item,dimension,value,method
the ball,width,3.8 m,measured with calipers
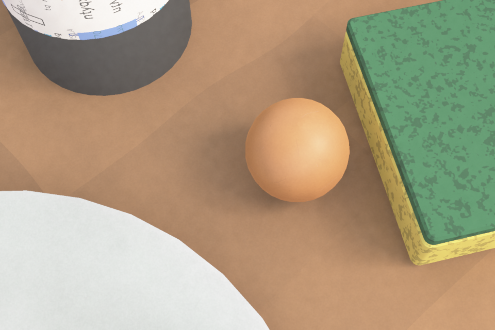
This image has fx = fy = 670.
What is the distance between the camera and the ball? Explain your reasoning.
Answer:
3.8 m can't be right, so I'll go by the picture.
Physical size ≈ 3.8 cm
Endpoints: (245, 150), (349, 150)
Size in pixels = 349 - 245 = 104 px
Depth = focal length × physical size / size in pixels = 670 × 3.8 / 104 = 24.5 cm
